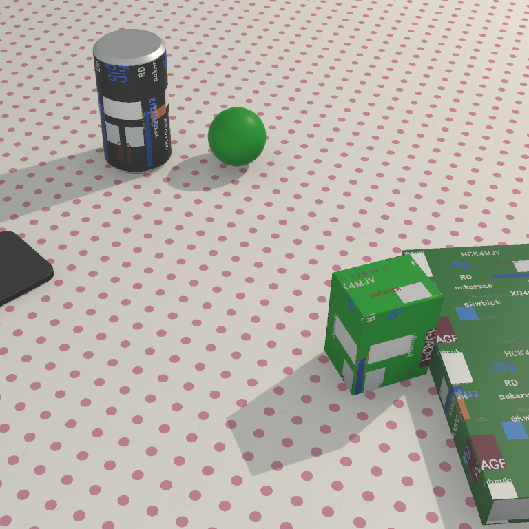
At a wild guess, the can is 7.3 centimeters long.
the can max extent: 13.3 centimeters.
